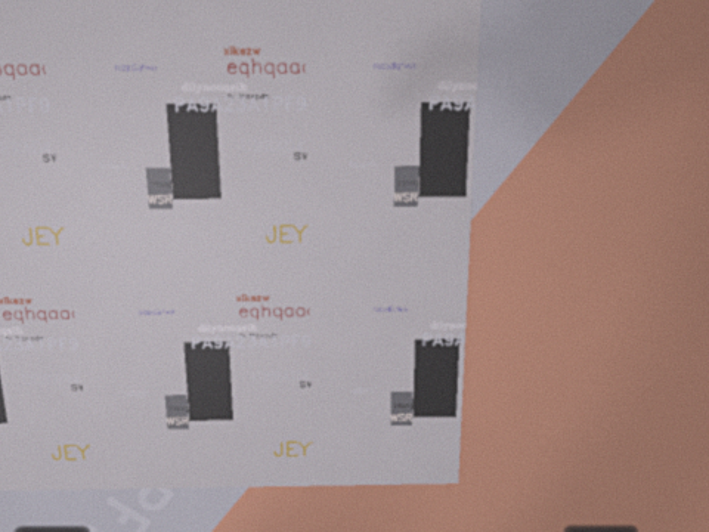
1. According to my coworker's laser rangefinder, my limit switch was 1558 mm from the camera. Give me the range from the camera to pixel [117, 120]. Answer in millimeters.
256 mm, roughly.
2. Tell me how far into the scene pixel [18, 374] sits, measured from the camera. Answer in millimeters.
Depth: 282 mm.
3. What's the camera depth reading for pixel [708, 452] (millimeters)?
306 mm, roughly.
